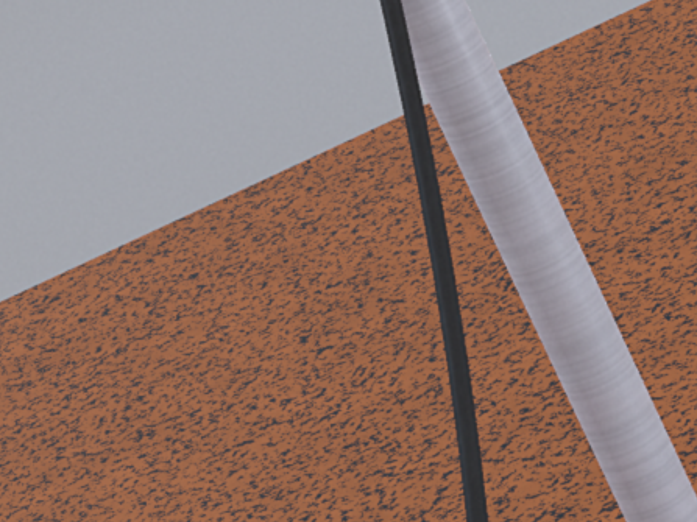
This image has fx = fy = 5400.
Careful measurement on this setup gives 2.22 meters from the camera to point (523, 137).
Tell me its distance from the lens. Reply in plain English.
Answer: The range from the camera to point (523, 137) is 2.22 meters.
